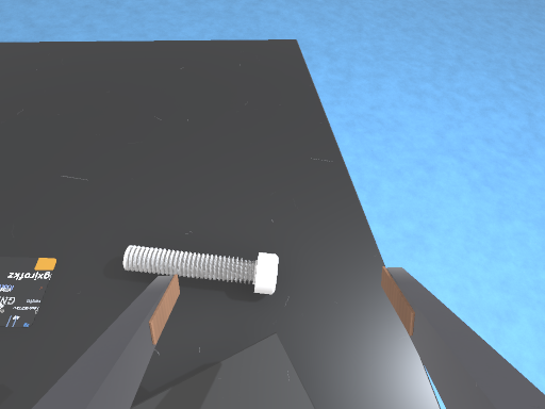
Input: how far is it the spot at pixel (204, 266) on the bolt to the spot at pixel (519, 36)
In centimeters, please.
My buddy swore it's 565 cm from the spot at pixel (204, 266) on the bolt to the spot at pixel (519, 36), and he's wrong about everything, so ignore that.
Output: 273.2 cm
